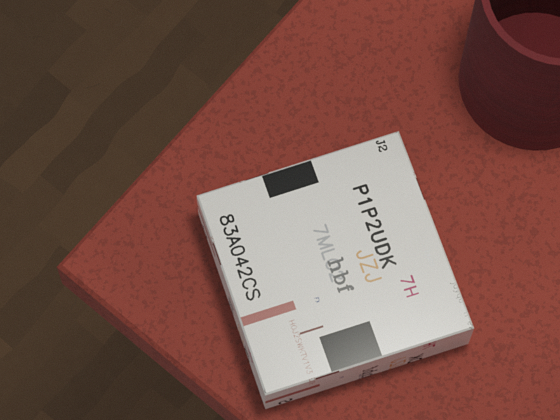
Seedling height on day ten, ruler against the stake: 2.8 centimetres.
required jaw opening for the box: 9.3 centimetres
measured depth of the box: 84.5 centimetres
